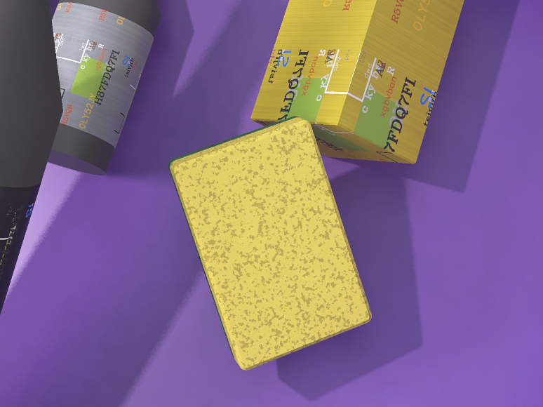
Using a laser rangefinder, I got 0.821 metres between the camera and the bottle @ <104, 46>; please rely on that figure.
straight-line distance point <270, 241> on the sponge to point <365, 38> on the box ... 0.117 metres
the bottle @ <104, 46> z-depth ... 0.821 metres
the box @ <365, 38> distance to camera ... 0.784 metres
